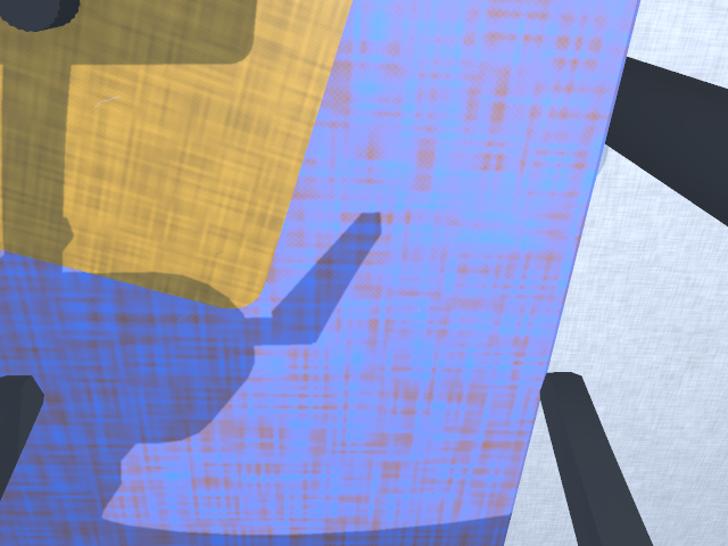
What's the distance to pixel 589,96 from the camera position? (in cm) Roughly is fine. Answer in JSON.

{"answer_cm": 18}

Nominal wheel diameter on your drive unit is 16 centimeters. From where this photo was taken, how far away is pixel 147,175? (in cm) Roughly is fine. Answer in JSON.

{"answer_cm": 19}

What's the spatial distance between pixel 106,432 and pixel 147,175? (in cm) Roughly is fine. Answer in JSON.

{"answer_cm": 12}

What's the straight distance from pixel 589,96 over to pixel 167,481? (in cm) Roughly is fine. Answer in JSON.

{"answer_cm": 23}

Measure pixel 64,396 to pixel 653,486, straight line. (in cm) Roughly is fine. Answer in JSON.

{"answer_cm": 126}

